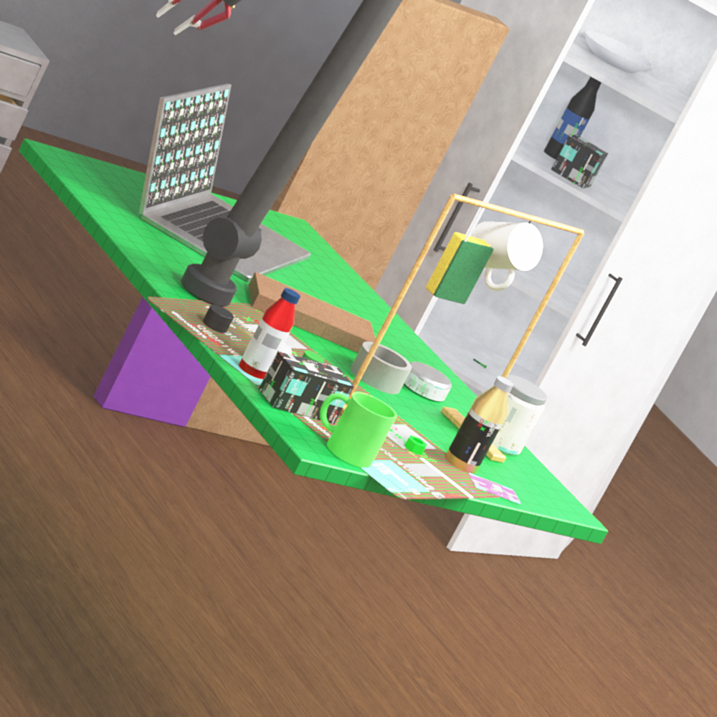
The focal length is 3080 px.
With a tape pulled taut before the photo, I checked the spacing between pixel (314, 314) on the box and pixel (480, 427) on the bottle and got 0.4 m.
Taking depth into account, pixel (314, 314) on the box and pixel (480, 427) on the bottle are 0.4 m apart.
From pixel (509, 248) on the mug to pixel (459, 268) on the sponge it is 0.08 m.
